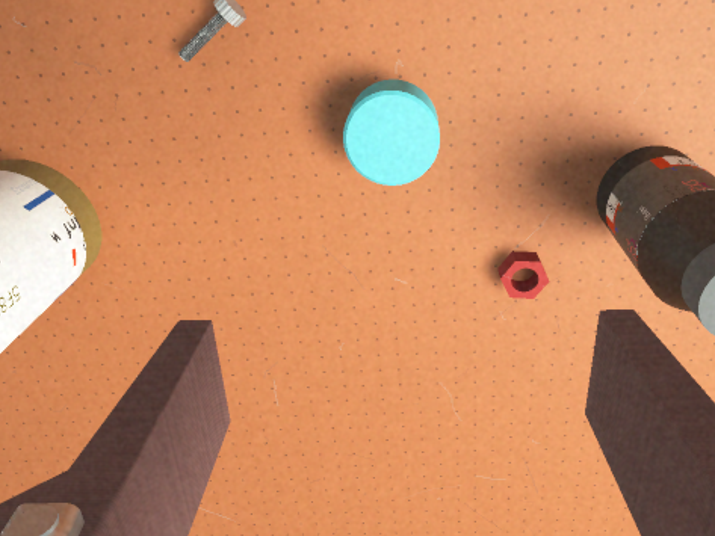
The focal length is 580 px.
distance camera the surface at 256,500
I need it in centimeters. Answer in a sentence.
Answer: The camera sees the surface at 256,500 at a depth of 36 centimeters.
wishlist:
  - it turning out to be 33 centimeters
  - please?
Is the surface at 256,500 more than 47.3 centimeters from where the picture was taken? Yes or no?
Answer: no
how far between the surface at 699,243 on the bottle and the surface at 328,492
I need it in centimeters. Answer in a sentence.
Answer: The segment joining the surface at 699,243 on the bottle and the surface at 328,492 has a length of 25.7 centimeters.
